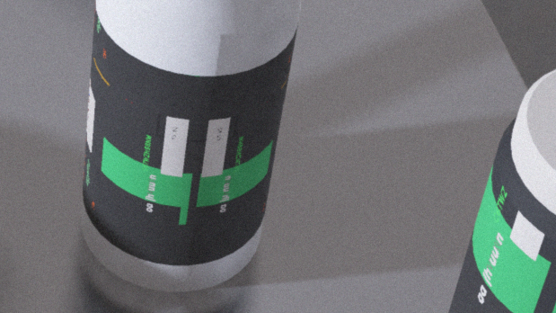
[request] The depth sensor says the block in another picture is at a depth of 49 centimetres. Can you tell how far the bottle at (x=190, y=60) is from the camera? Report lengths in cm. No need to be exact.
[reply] 57
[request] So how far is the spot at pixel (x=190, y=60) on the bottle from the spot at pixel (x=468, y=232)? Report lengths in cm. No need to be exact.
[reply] 17
